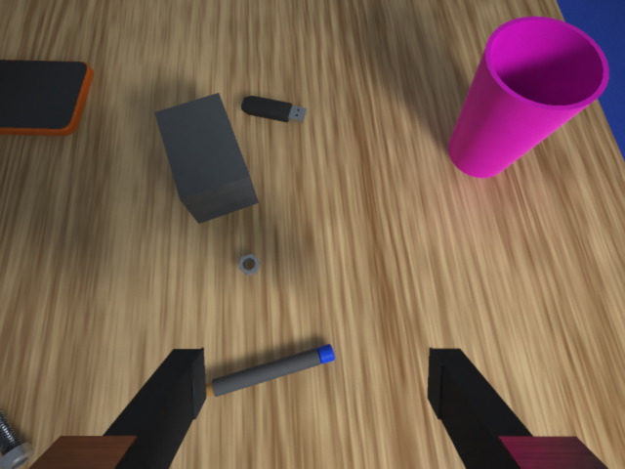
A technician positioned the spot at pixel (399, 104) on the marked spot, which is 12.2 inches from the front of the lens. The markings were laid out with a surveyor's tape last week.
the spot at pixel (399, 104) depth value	12.2 inches.
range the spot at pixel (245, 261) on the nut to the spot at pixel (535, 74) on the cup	9.1 inches.
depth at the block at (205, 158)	9.7 inches.
